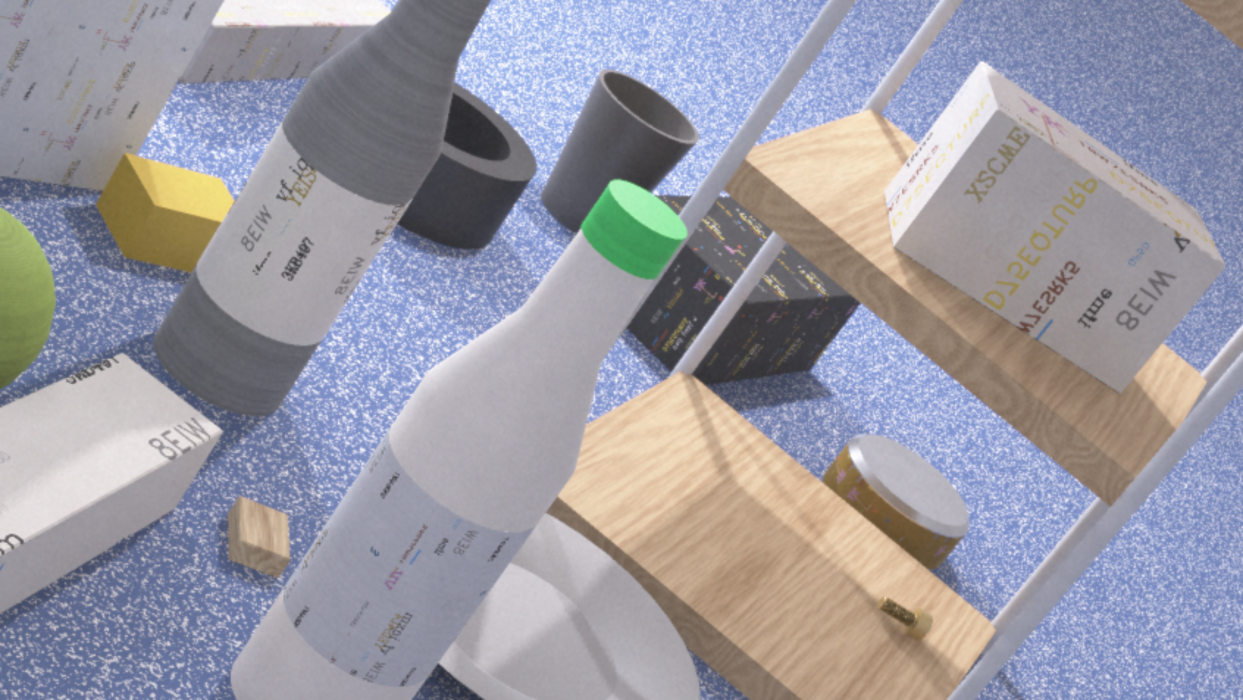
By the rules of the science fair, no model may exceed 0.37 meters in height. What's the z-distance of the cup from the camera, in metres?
1.279 m
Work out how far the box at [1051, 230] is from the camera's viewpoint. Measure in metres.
0.961 m
